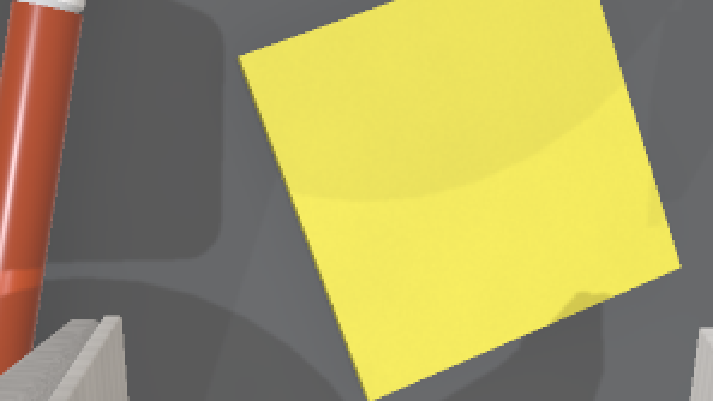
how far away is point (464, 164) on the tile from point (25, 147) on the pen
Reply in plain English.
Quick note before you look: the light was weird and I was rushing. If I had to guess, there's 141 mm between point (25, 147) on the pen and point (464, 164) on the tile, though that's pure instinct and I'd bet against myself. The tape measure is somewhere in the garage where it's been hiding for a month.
Estimated: 63 mm.
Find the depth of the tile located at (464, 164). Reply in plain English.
157 mm, roughly.
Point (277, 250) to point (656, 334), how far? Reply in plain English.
About 65 mm, straight-line.
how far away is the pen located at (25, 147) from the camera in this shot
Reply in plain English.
It's 139 mm away.
